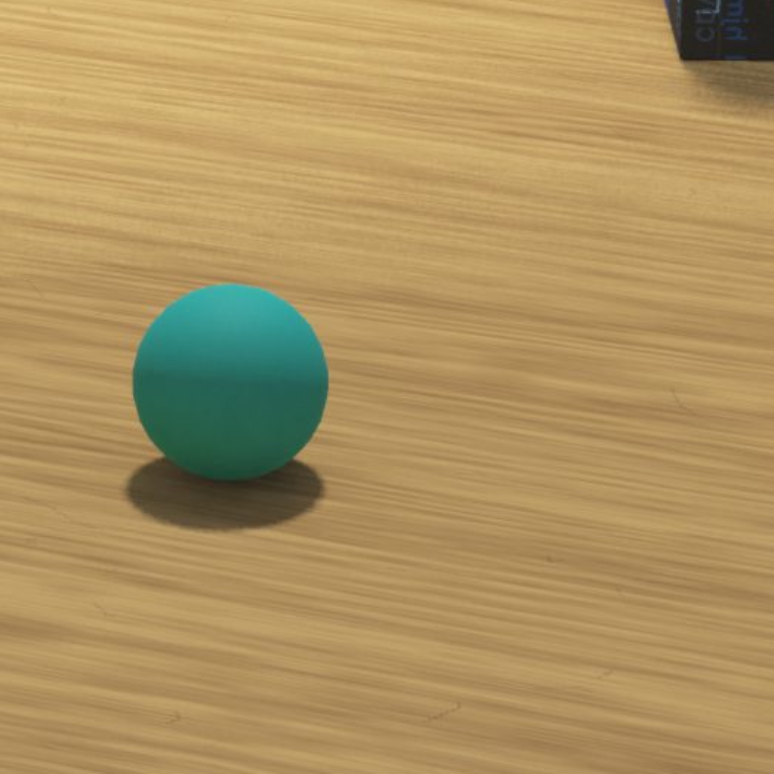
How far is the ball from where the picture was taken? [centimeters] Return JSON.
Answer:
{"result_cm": 71.6}
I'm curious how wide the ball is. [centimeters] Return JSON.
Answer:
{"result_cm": 3.2}
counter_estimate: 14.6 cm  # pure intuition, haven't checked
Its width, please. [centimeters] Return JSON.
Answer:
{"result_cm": 3.2}
